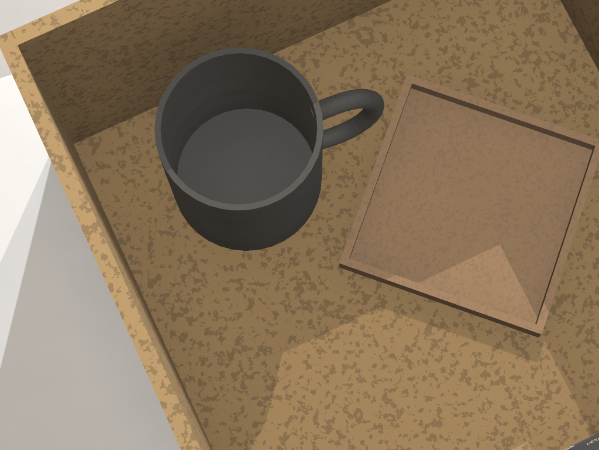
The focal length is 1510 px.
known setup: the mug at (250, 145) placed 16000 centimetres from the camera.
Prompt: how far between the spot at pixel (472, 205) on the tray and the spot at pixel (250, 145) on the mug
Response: 12.7 centimetres.

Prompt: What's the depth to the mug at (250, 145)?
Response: Roughly 84.2 centimetres. The 16000 centimetres figure must have the wrong number or unit.

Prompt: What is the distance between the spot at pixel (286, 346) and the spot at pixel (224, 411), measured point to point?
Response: 4.8 centimetres.

